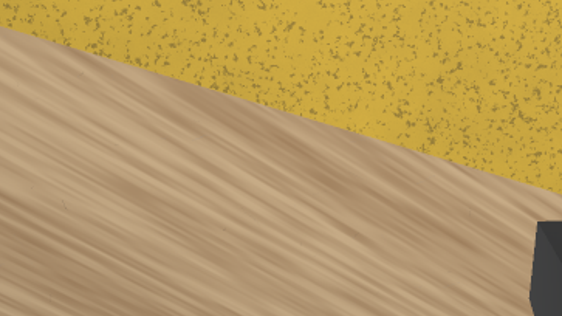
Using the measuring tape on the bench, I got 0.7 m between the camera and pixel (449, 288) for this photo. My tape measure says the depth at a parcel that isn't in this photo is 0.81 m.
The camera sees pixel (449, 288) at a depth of 0.7 m.
